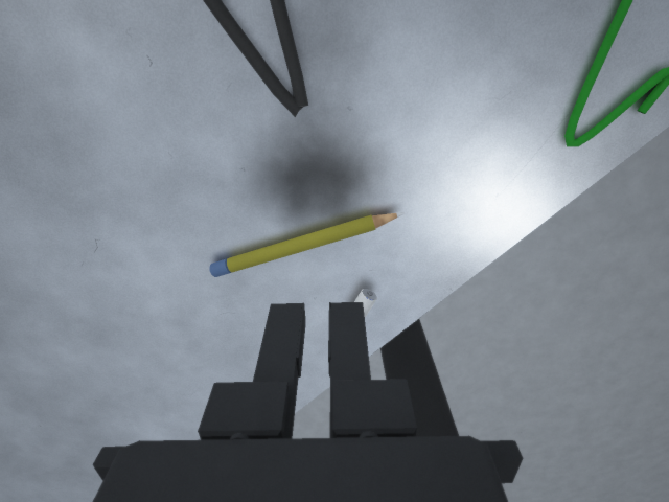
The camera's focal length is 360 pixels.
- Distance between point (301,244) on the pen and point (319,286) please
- 3.5 cm
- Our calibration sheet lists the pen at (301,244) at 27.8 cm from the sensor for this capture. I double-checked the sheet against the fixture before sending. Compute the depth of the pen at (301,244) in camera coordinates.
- 27.8 cm
